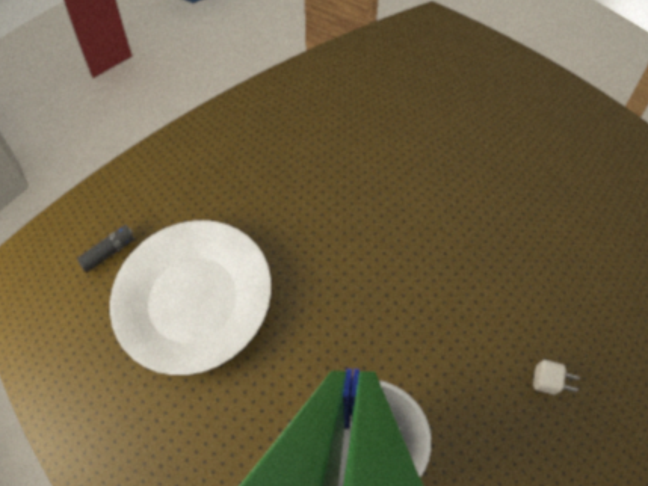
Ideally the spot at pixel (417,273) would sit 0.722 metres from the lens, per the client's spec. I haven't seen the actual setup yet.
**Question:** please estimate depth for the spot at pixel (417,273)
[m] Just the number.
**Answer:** 0.43

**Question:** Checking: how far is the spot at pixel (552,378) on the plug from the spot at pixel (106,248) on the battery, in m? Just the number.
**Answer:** 0.481

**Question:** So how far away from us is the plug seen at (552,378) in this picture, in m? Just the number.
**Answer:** 0.341

